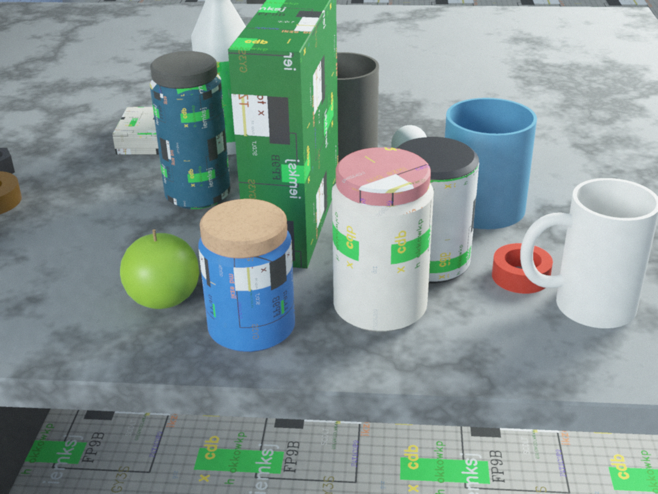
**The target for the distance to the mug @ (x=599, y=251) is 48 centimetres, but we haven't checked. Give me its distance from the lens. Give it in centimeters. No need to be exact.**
The mug @ (x=599, y=251) sits about 67 centimetres away.

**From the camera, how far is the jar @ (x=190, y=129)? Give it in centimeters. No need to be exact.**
I'd estimate 82 centimetres.

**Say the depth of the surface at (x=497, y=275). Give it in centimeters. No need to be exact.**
It's roughly 76 centimetres from the lens.

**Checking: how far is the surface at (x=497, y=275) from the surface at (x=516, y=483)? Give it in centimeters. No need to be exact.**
approx 99 centimetres

